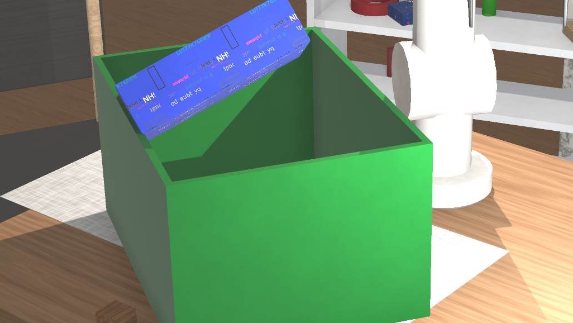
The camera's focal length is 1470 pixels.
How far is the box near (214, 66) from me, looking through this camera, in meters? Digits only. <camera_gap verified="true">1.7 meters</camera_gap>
1.7
